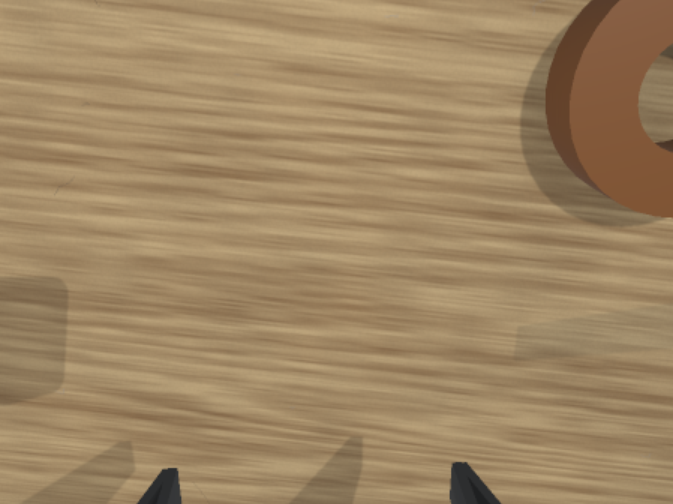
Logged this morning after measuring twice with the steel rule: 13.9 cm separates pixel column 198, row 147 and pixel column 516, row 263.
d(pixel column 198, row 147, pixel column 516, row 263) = 13.9 cm
